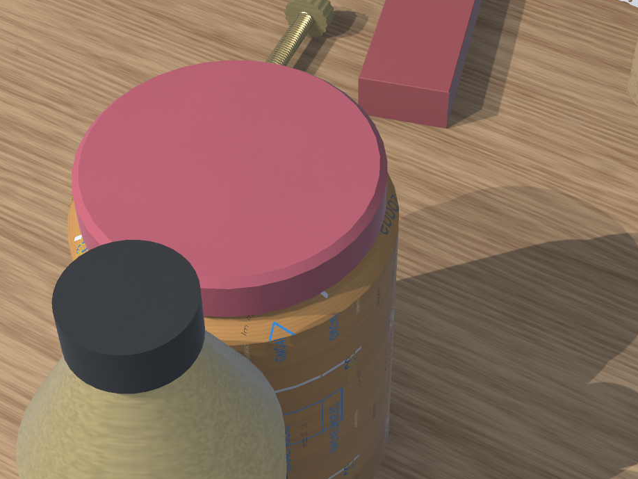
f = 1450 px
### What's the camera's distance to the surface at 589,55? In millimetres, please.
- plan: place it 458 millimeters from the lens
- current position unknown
around 589 millimeters

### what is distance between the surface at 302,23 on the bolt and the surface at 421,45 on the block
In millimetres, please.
around 52 millimeters

